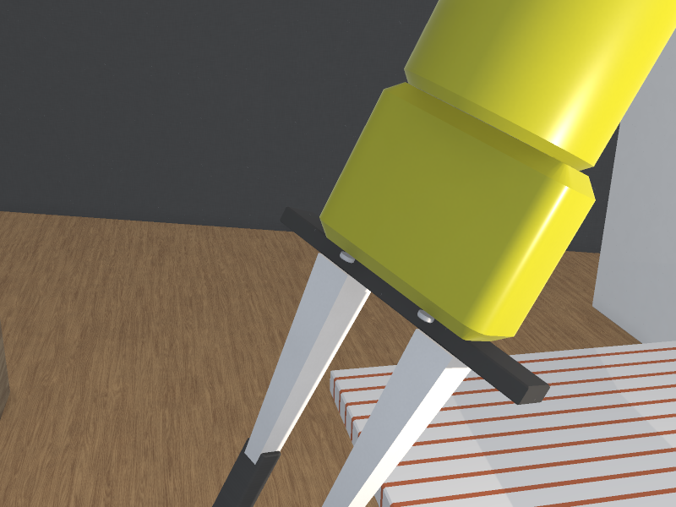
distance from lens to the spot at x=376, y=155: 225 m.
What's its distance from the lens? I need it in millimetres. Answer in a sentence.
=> Roughly 225 mm. The 225 m figure must have the wrong number or unit.
